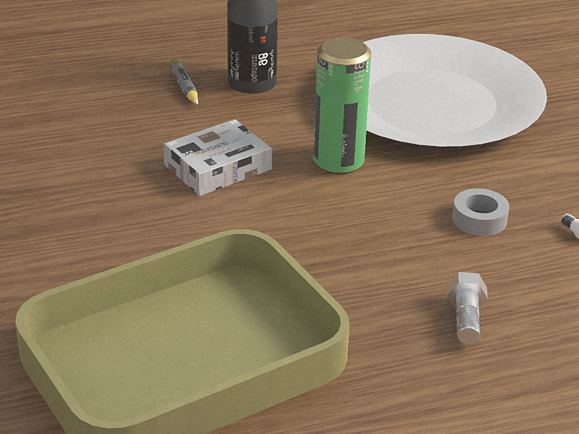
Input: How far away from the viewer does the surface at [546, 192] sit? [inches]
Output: 50.7 in, roughly.
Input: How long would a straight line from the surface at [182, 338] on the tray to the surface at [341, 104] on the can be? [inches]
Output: Just about 12.1 in.
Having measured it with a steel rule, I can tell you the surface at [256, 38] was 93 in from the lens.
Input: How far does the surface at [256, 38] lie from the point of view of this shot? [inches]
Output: The camera is 93 in from the surface at [256, 38].
